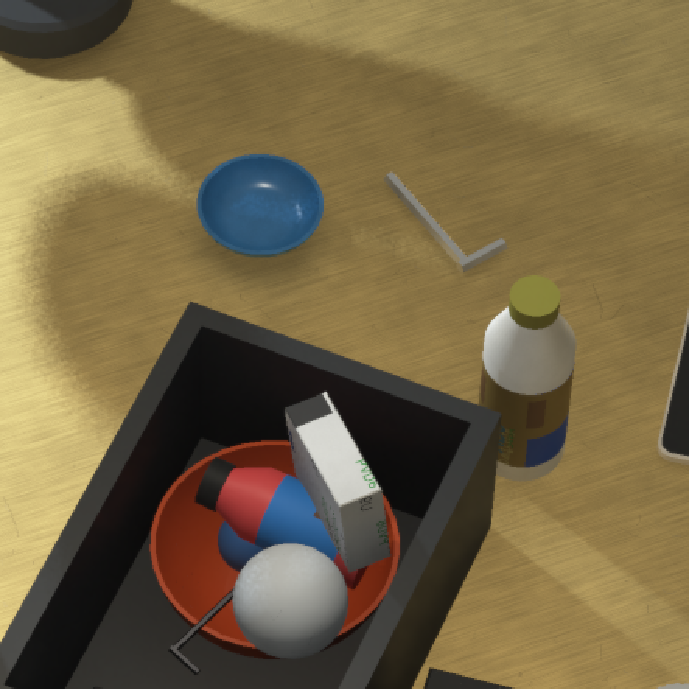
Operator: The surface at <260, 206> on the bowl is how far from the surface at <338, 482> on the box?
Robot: Approximately 35 cm.
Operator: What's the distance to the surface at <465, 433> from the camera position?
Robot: Approximately 270 cm.
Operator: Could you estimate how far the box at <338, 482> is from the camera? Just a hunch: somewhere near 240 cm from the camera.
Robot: Approximately 262 cm.
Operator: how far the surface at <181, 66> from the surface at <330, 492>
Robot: Approximately 47 cm.
